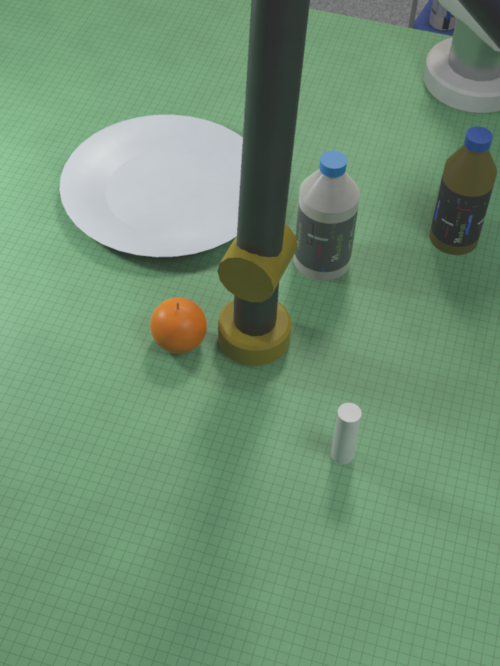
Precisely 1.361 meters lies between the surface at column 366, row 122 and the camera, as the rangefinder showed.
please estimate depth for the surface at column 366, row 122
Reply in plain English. 1.361 meters, as you mentioned.
